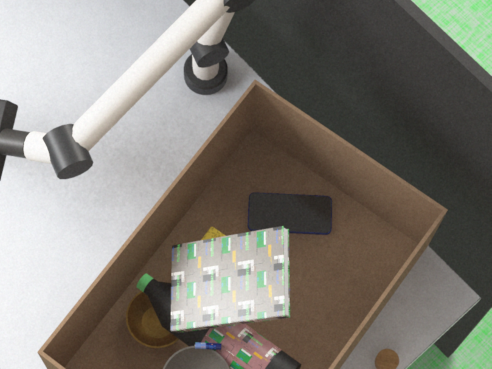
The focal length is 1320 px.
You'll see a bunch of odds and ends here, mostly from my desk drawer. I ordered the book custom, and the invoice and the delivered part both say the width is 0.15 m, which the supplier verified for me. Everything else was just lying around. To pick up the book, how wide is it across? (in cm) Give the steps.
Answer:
Actual size = 15.0 cm, as given
Answer: 15.0 cm
